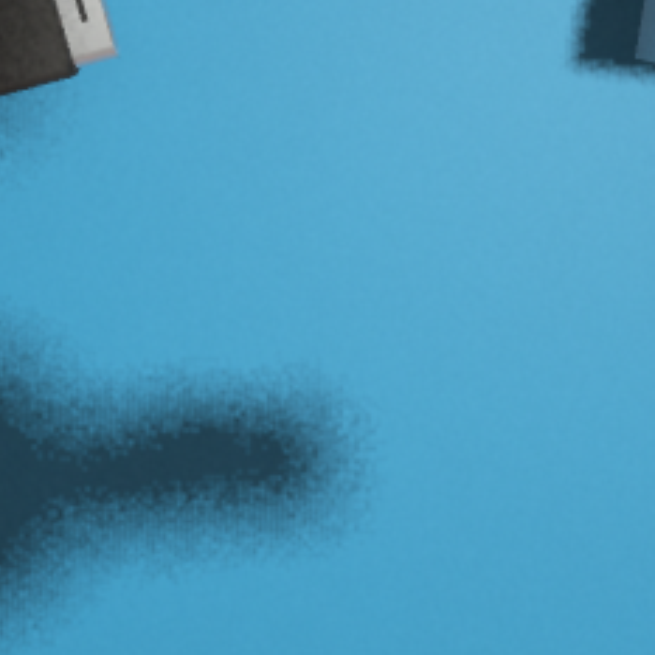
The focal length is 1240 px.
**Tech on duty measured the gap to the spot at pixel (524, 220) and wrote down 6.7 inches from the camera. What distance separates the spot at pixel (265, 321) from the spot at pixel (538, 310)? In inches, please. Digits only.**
1.5

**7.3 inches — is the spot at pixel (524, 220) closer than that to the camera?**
Yep

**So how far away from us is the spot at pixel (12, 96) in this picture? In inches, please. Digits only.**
6.4

